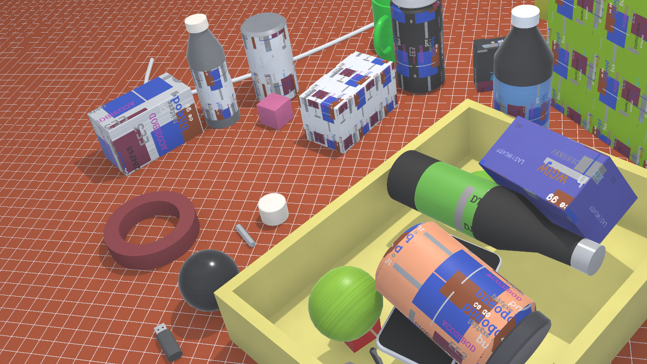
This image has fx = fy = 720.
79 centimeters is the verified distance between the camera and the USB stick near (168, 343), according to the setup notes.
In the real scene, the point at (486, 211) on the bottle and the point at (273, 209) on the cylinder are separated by 28 centimeters, point to point.
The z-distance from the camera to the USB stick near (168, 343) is 79 centimeters.
